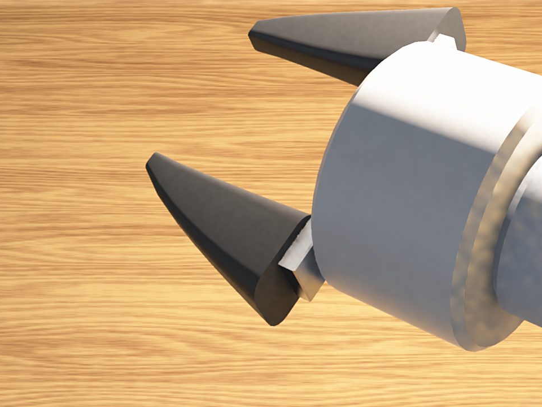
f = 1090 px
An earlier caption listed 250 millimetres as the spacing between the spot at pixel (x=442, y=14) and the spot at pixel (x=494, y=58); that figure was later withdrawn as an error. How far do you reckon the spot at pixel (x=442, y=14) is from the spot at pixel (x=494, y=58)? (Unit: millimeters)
About 563 millimetres.
